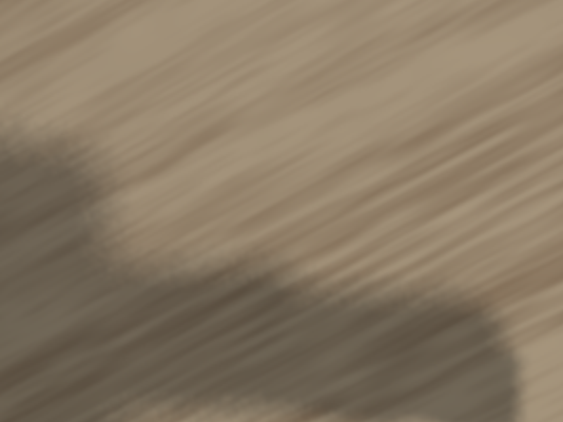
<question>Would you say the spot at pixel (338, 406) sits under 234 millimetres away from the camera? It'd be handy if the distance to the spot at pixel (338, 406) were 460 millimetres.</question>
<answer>Yes</answer>
